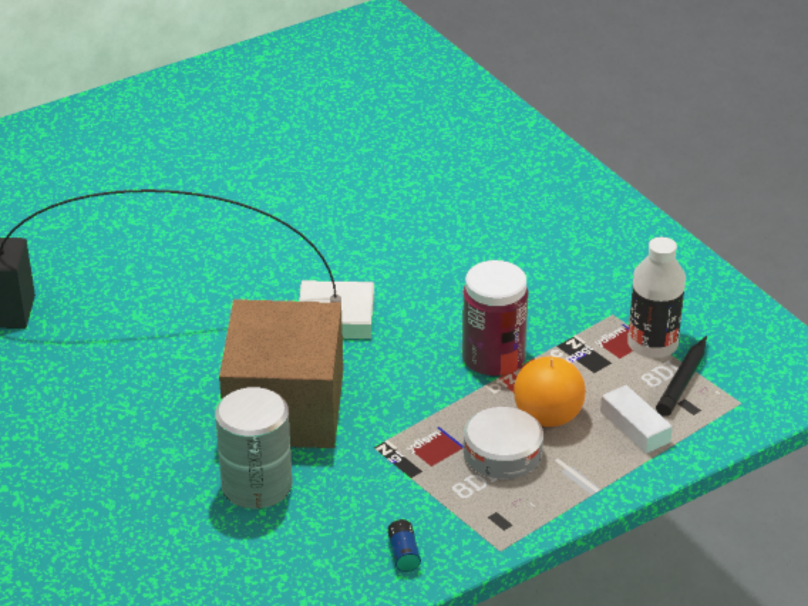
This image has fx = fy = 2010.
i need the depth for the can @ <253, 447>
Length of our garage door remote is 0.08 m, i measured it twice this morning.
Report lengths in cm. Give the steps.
Physical span ≈ 12.5 cm
Endpoints: (250, 389), (257, 508)
Apparent span = √((257 − 250)² + (508 − 389)²) = 119 px
Depth = focal length × physical span ÷ apparent span = 2010 × 12.5 ÷ 119 = 211.1 cm
